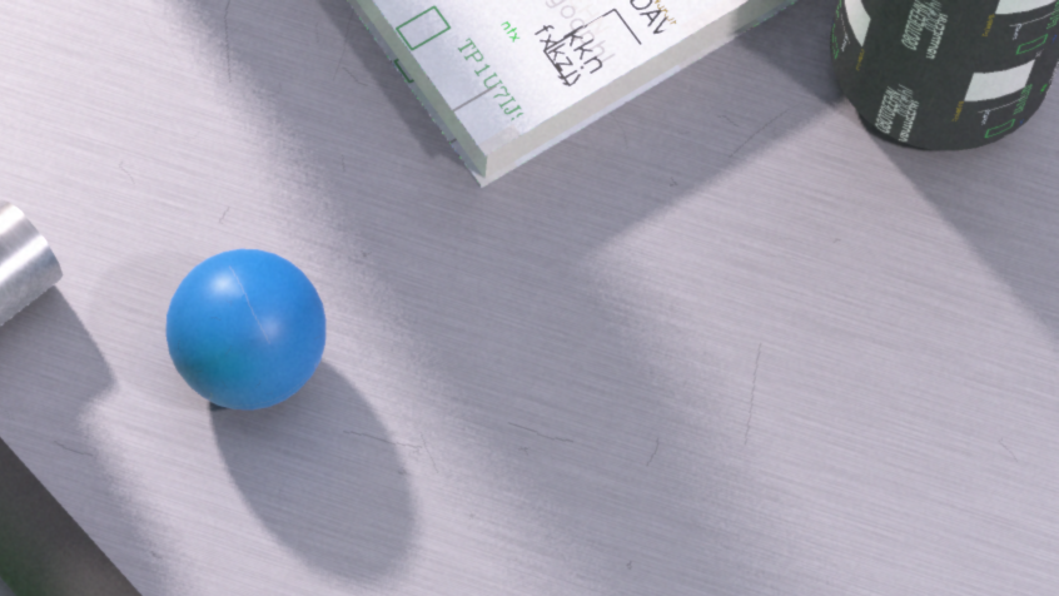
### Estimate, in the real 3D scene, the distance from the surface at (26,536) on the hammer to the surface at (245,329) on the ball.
7.8 cm

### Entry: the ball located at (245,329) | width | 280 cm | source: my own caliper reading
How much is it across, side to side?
Roughly 4.1 cm. The 280 cm figure must have the wrong number or unit.

